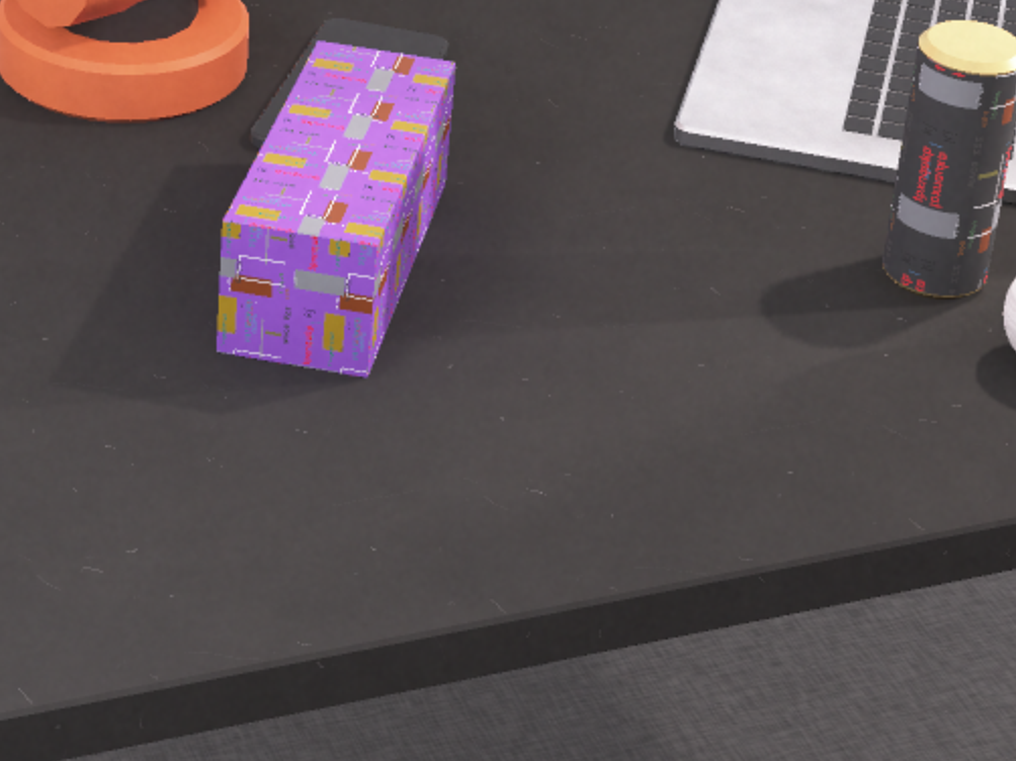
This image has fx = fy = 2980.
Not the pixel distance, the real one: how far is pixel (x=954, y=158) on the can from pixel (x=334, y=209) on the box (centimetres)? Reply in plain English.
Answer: It comes to 31 cm.
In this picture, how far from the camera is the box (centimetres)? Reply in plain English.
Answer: Close to 138 cm.
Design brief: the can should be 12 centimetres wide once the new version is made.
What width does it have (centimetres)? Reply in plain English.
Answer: Around 5 cm, I'd say.
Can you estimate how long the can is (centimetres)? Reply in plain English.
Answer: Around 14 cm long.
